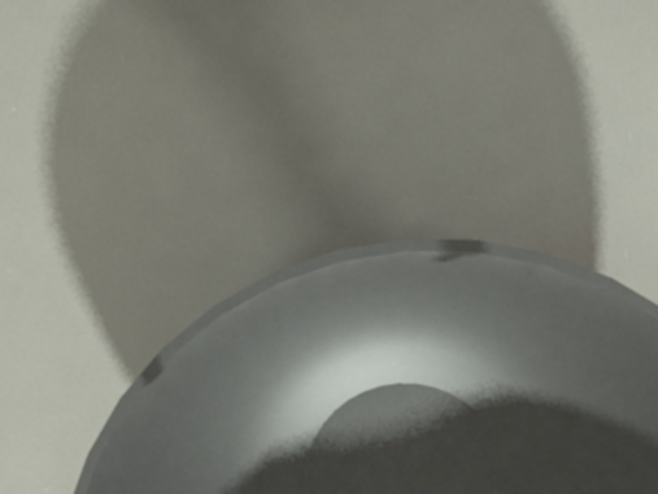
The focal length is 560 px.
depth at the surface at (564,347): 0.184 m
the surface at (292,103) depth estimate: 0.217 m
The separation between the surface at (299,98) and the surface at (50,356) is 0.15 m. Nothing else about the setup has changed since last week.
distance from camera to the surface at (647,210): 0.221 m
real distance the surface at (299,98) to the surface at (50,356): 0.15 m
